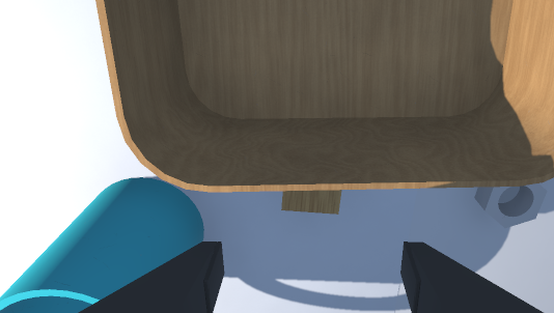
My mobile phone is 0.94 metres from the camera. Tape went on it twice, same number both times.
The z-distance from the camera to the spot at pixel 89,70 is 0.24 metres.
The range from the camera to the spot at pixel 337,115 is 0.24 metres.
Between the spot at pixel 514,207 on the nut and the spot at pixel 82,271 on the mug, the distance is 0.23 metres.
